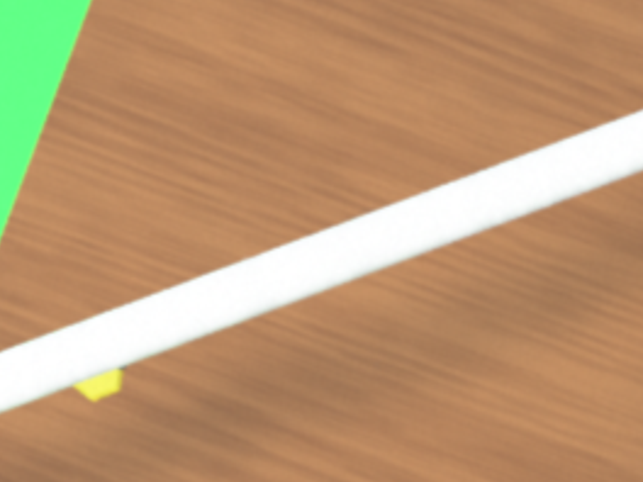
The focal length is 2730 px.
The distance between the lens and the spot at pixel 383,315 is 59.8 cm.
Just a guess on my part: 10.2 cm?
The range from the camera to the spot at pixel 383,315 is 59.8 cm.
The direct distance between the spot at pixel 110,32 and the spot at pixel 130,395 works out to 8 cm.
